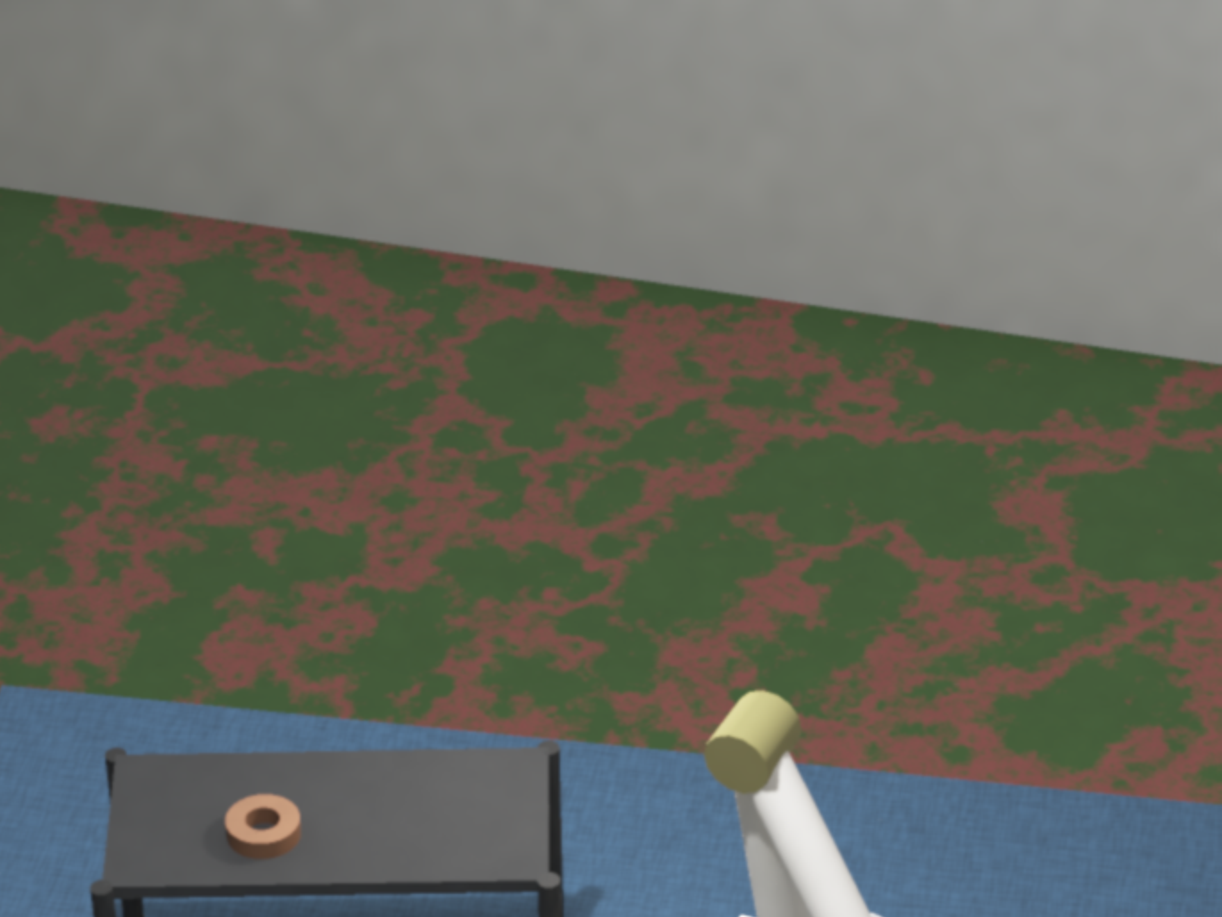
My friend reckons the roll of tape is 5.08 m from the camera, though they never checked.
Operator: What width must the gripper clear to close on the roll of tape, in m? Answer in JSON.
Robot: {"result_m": 0.06}
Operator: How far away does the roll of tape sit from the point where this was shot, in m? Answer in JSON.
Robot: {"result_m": 4.11}
